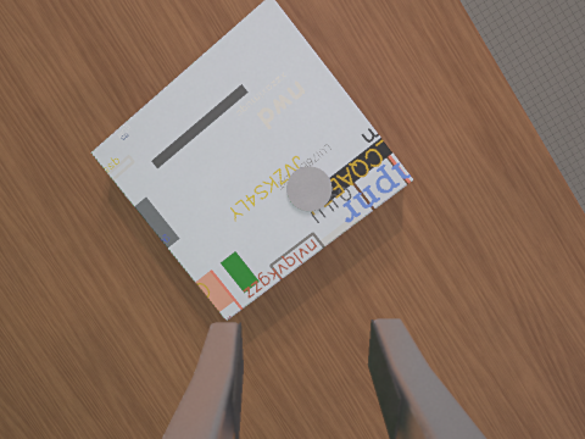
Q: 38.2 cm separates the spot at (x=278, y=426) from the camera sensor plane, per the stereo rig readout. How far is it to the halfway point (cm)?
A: 19.1 cm
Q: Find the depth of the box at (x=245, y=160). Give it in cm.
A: 32 cm
